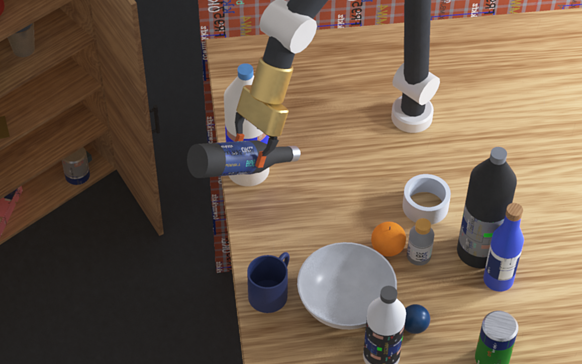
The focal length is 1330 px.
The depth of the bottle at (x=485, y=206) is 2.48 metres.
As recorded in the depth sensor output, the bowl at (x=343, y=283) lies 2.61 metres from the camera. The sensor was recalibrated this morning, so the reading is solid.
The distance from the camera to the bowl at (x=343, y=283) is 2.61 metres.
